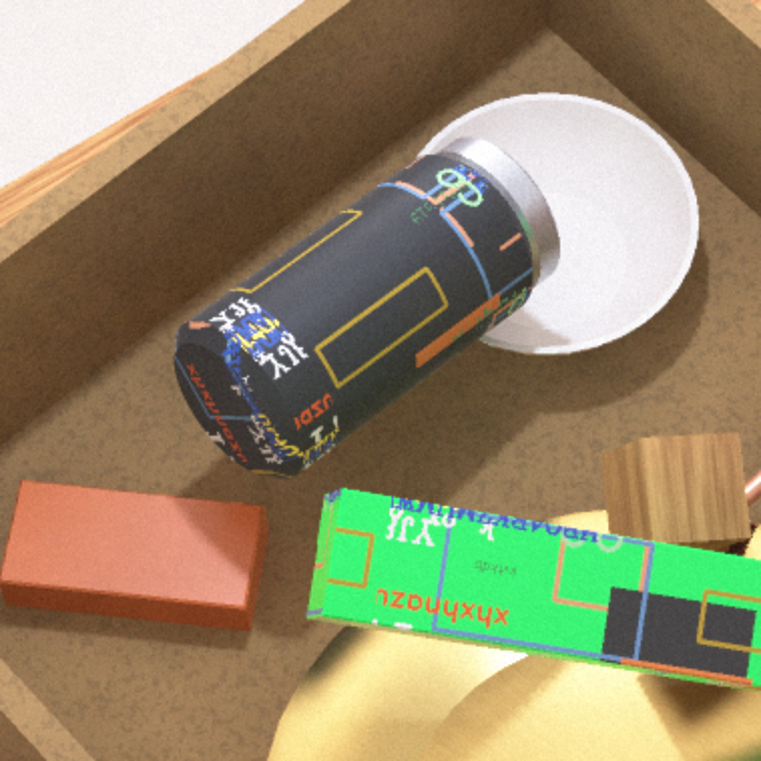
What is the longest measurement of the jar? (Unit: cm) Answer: 15.8
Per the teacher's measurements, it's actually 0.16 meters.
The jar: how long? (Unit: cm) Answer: 16
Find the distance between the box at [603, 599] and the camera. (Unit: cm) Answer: 116.9
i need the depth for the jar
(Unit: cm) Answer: 126.1
